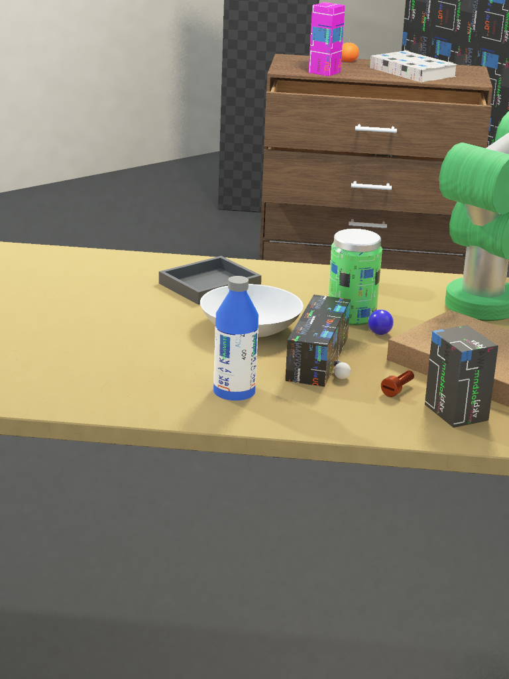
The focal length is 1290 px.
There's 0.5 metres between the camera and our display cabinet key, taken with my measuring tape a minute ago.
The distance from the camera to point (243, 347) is 1.9 metres.
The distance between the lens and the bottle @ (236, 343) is 1.9 metres.
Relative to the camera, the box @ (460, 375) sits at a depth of 1.9 metres.
